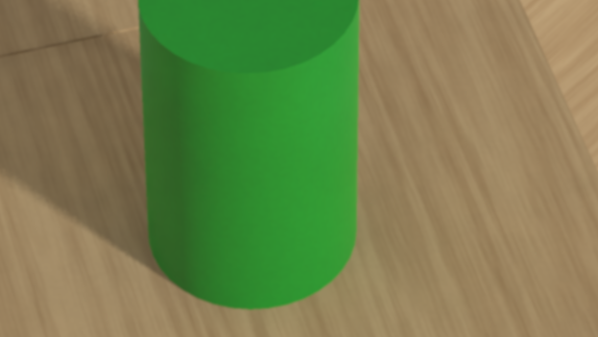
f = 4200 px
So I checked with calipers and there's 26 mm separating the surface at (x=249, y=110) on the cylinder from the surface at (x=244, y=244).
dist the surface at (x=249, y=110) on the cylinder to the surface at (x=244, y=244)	26 mm
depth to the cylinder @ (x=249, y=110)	532 mm
